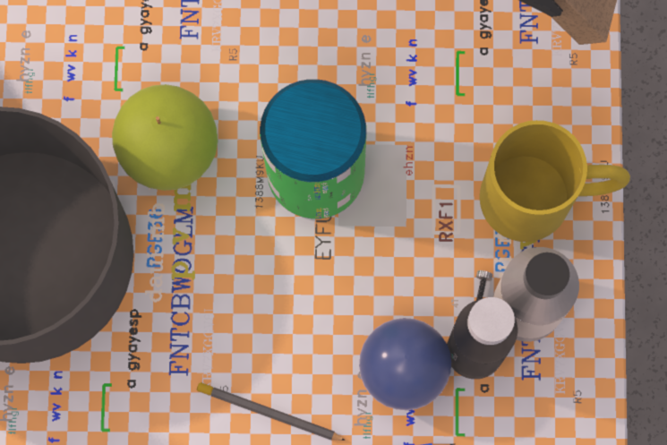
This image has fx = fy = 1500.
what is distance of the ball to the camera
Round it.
105 centimetres
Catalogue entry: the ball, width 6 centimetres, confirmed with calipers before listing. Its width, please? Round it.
6 centimetres
